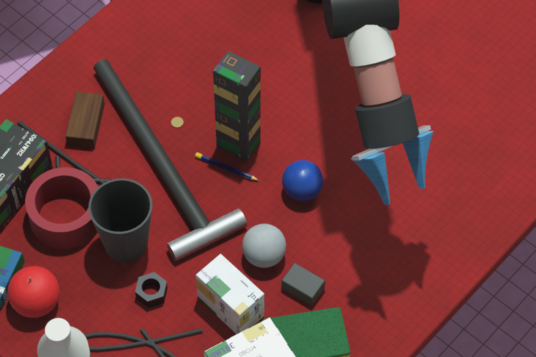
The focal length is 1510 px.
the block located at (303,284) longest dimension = 5 cm
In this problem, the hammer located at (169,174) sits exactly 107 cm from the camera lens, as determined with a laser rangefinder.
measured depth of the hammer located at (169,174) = 107 cm
